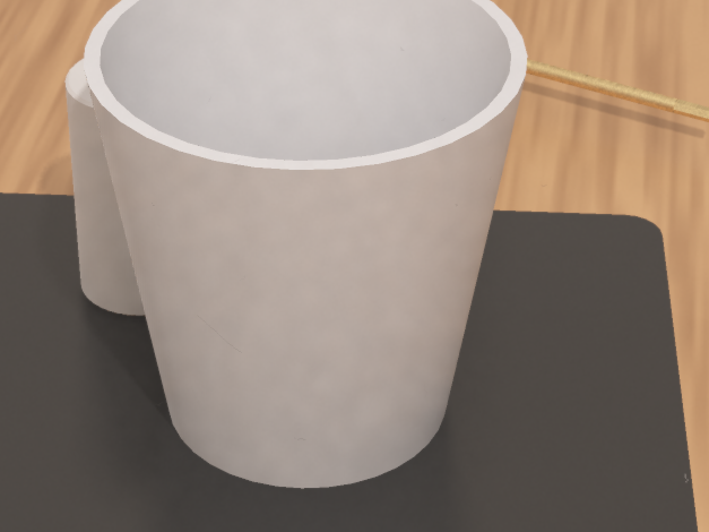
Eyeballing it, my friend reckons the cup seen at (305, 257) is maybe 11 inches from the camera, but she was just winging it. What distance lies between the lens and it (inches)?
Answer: 15.1 inches
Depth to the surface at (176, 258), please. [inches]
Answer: 15.5 inches
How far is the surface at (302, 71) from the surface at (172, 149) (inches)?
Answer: 3 inches
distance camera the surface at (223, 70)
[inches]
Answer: 17.3 inches
